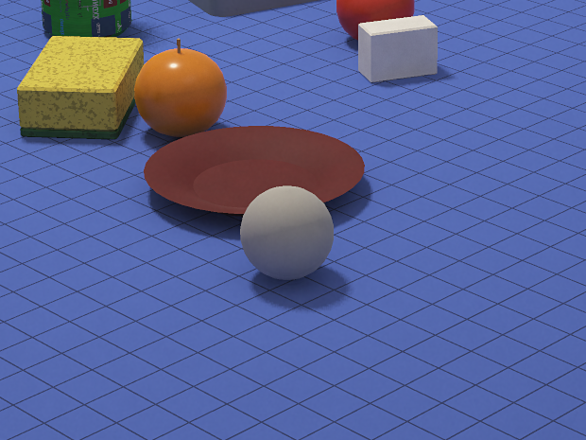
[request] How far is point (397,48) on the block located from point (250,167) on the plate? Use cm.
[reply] Around 20.2 cm
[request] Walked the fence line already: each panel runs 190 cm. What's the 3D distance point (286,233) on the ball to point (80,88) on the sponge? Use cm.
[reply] Around 28.8 cm
